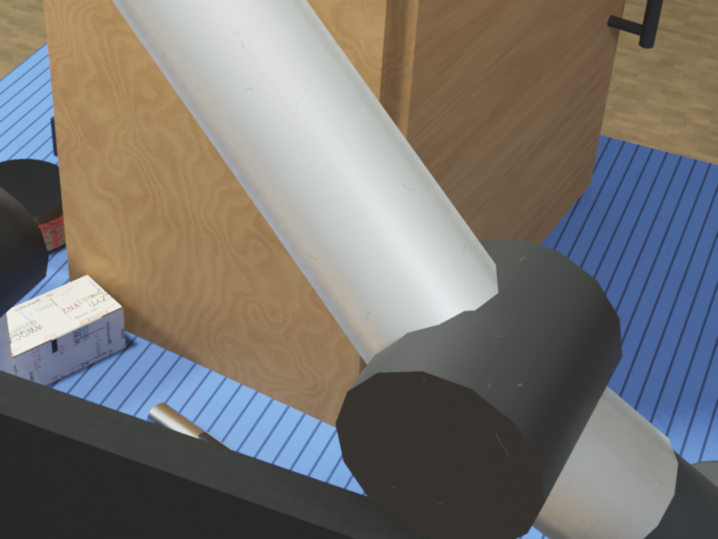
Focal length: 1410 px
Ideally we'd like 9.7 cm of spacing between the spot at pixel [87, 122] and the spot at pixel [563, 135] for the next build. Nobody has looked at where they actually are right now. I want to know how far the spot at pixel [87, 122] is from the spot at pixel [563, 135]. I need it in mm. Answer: about 345 mm
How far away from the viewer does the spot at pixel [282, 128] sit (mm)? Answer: about 435 mm
